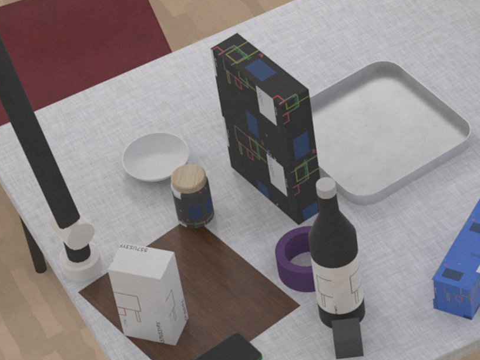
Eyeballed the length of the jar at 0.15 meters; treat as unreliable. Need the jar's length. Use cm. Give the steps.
Distance ~ 333.8 cm
Edges: (186, 165), (198, 227)
Size in pixels = sqrt((198 - 186)**2 + (227 - 165)**2) = 63 px
Focal length ~ 1940 px
Actual size = distance * size in pixels / focal length = 333.8 * 63 / 1940 = 10.8 cm
